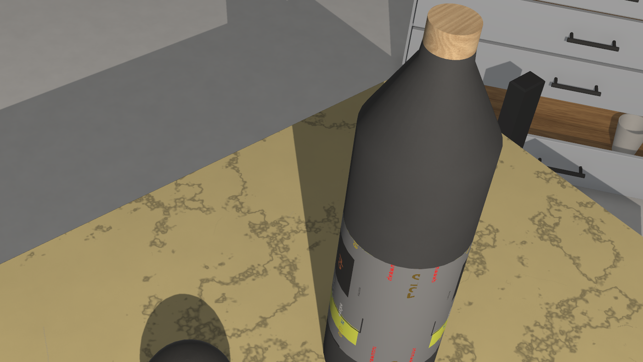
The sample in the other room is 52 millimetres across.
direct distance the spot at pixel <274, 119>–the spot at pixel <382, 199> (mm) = 1794
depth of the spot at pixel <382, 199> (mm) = 501
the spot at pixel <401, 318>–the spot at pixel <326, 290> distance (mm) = 150
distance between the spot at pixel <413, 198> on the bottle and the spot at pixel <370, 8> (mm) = 2282
